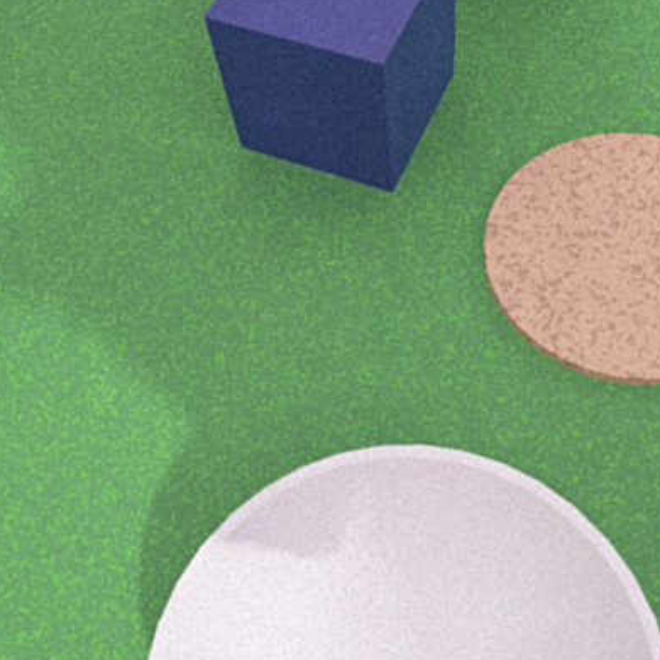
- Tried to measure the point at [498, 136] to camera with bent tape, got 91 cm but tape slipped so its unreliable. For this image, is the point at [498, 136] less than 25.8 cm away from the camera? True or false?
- False
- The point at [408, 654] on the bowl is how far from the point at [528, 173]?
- 15.3 cm
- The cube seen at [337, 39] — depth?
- 25.8 cm
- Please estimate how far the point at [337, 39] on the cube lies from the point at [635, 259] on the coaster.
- 10.8 cm
